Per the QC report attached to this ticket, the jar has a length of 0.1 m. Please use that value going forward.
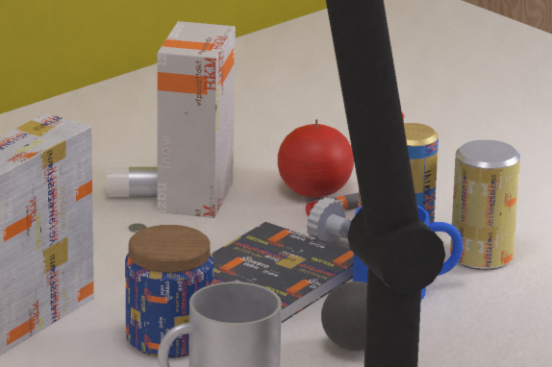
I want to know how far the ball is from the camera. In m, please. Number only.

2.4

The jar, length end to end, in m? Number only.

0.1

